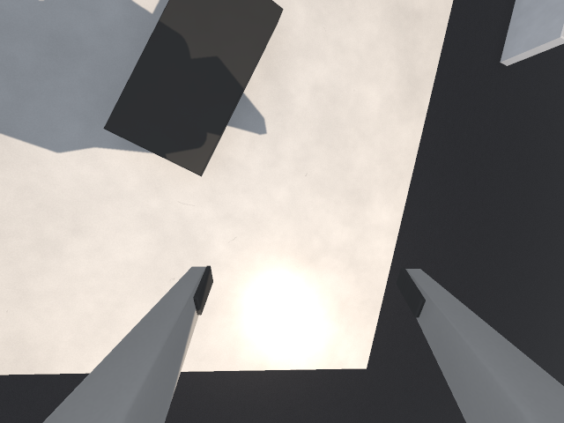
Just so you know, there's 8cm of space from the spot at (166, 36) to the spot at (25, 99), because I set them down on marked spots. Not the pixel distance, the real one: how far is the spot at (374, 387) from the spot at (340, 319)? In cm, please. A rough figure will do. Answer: 97cm
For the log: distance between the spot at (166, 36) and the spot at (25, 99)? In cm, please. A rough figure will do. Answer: 8cm
